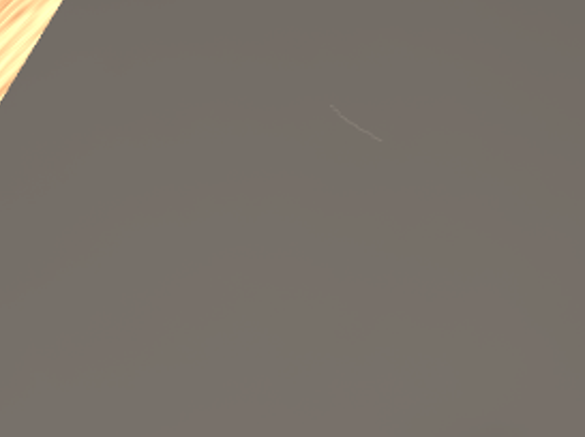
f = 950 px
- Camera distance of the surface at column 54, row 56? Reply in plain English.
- Its depth is about 12.7 in.
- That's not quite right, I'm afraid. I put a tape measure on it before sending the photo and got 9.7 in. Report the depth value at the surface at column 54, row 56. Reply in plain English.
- The answer is 9.7 in.
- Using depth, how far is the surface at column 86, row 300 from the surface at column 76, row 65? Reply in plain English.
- It comes to 2.3 in.
